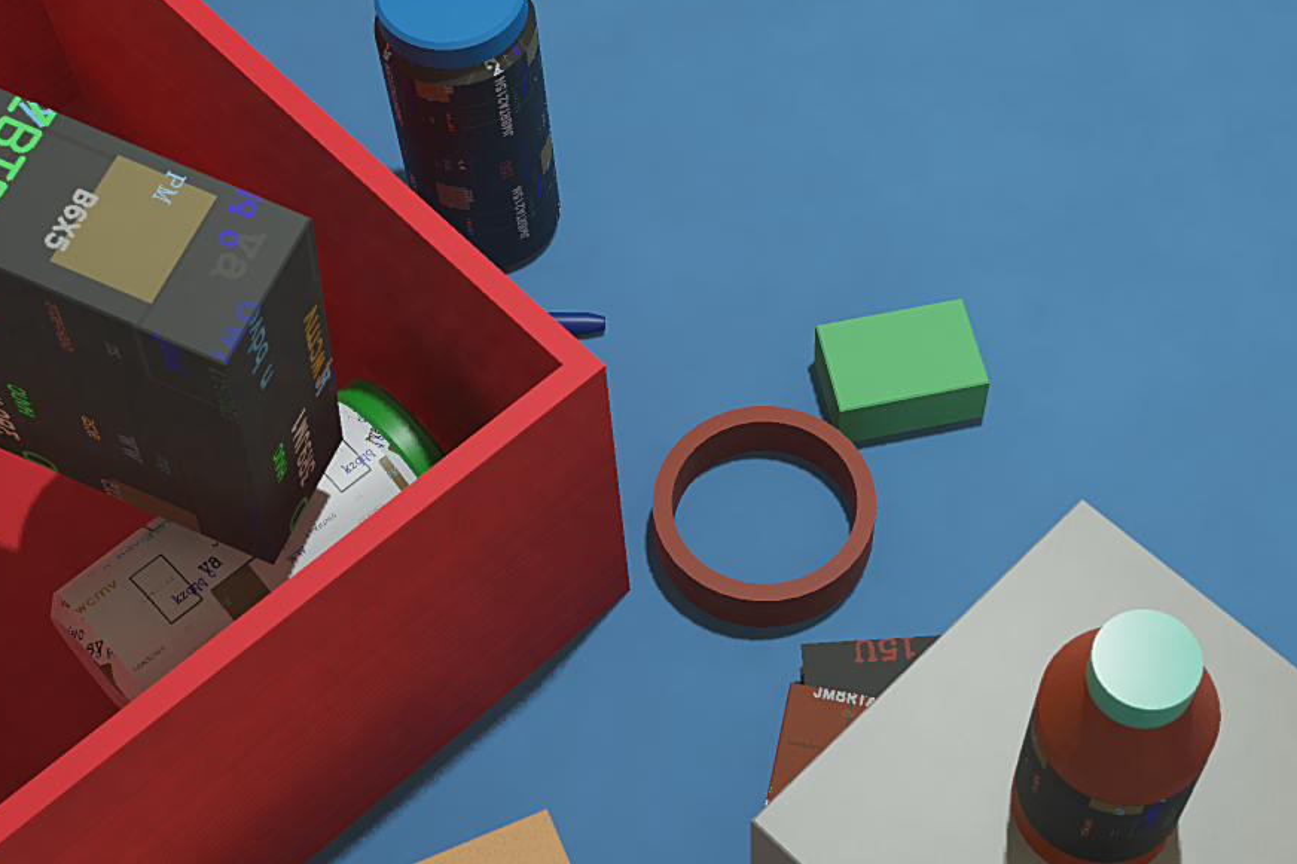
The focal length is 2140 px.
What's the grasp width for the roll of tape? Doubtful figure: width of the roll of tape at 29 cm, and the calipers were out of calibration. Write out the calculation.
Distance from the camera ≈ 86.8 cm
Edge pixels: (653, 516), (875, 516)
Size in pixels = 875 − 653 = 222 px
Actual size = distance from the camera × size in pixels / focal length = 86.8 × 222 / 2140 = 9.0 cm
